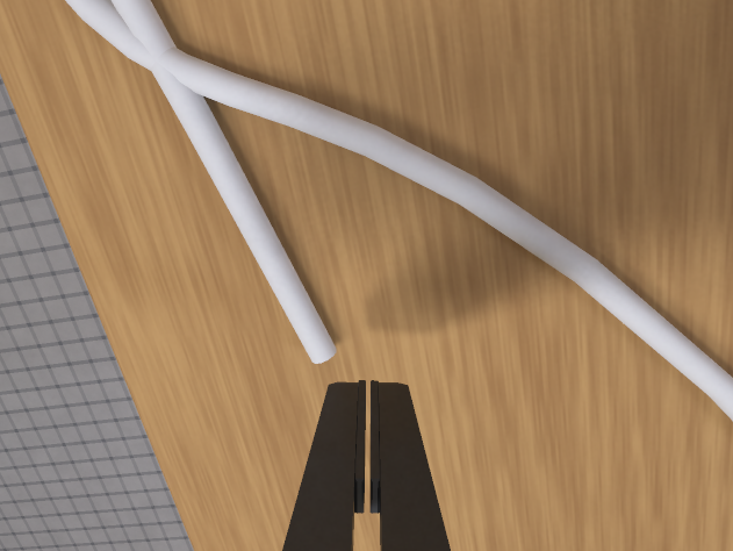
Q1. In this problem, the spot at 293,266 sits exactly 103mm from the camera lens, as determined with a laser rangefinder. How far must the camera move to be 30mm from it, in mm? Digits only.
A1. 73

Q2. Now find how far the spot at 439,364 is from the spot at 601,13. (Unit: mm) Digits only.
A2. 69

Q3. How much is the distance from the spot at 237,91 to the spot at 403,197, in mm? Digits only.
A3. 34

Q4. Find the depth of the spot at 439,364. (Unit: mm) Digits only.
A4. 110

